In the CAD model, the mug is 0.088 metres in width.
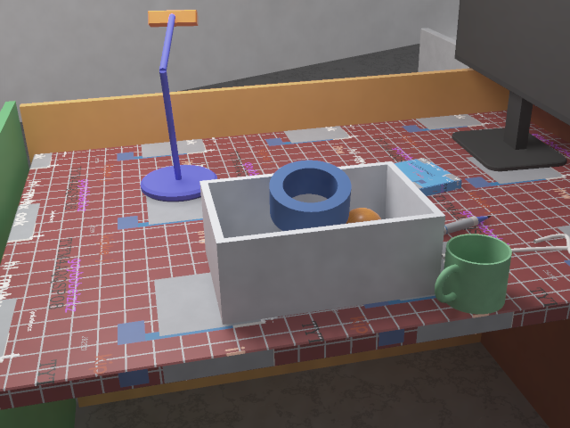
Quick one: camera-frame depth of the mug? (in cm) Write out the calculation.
Physical size = 8.8 cm, as given
Opposite edges: (443, 269), (508, 278)
Apparent size = sqrt((508 - 443)^2 + (278 - 269)^2) = 66 px
Focal length ≈ 670 px
Depth = focal length * physical size / apparent size = 670 * 8.8 / 66 = 89.3 cm
